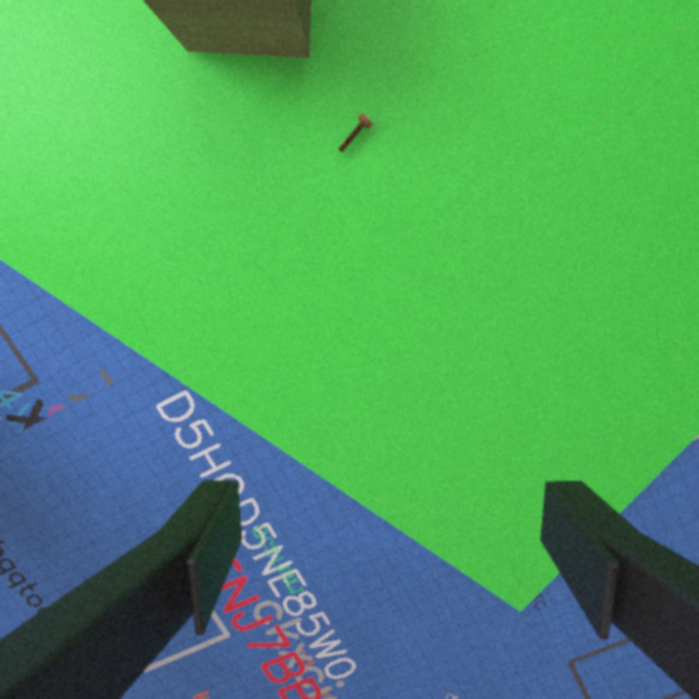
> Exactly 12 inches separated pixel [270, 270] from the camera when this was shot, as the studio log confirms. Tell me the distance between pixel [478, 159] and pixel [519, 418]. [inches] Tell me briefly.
Straight line: 7.1 inches.
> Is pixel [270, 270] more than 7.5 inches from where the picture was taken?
yep
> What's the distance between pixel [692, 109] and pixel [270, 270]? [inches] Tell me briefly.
I get 11.1 inches.
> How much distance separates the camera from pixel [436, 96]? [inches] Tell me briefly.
Depth: 11 inches.
